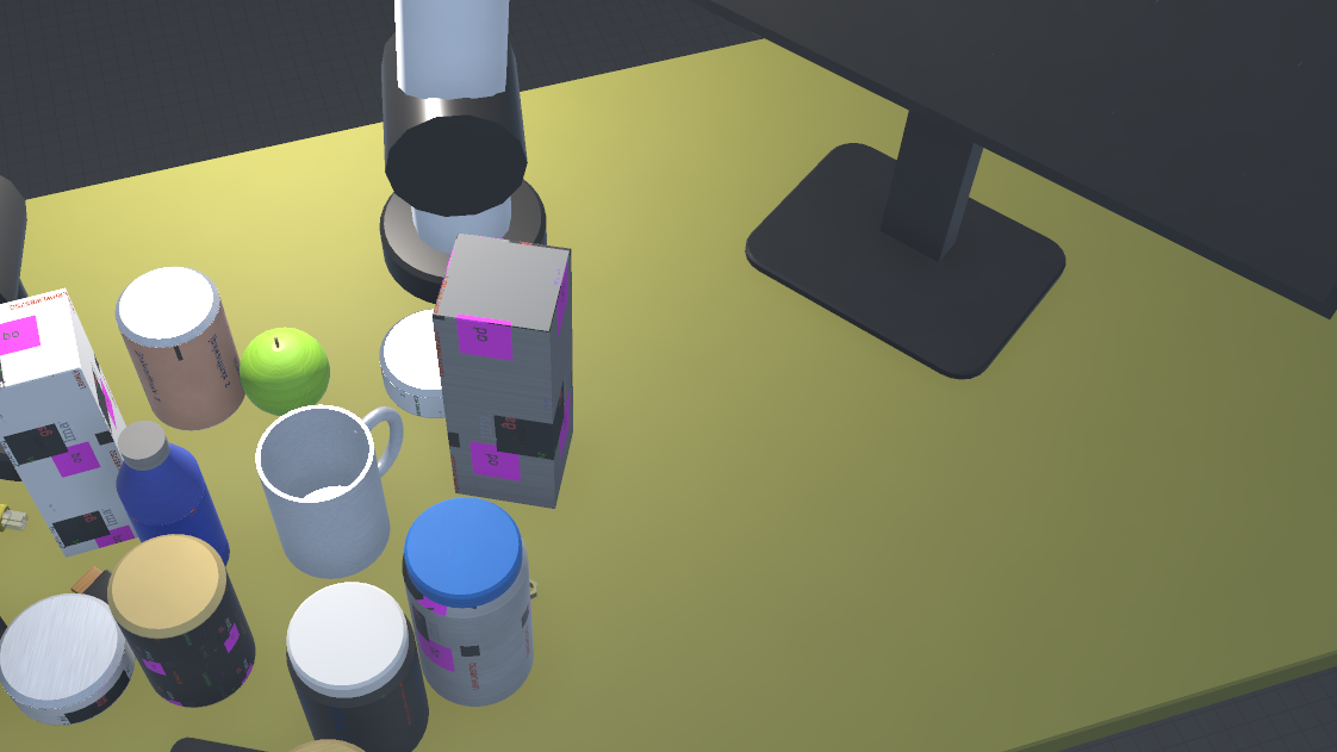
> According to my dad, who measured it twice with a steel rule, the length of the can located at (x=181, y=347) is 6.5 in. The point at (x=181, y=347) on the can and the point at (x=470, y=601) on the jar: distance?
16.5 in
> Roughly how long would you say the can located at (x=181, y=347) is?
6.5 in
